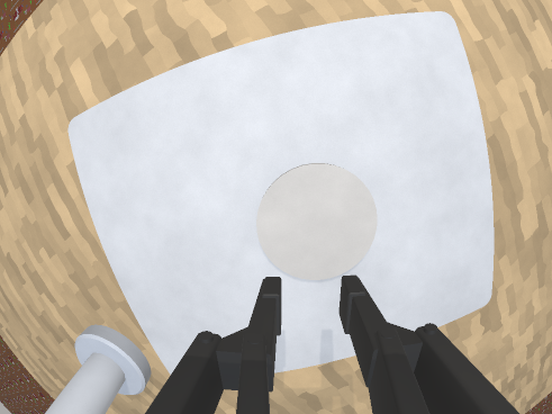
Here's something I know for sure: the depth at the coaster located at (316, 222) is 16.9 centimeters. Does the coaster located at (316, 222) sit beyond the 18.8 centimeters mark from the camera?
No
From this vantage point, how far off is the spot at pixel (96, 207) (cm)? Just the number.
17.7
